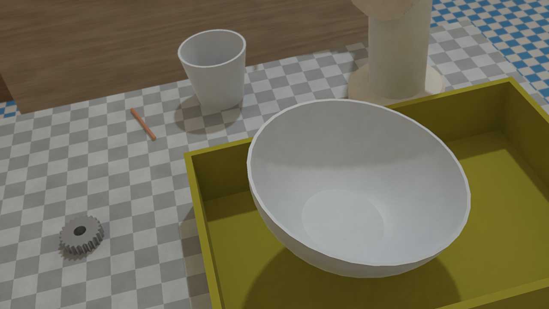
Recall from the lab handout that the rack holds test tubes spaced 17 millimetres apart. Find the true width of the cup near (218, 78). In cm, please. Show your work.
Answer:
Depth: about 76.7 cm
Endpoints: (184, 69), (244, 69)
Span in the image = 244 - 184 = 60 px
Focal length: about 590 px
Physical span = depth * span in the image / focal length = 76.7 * 60 / 590 = 7.8 cm
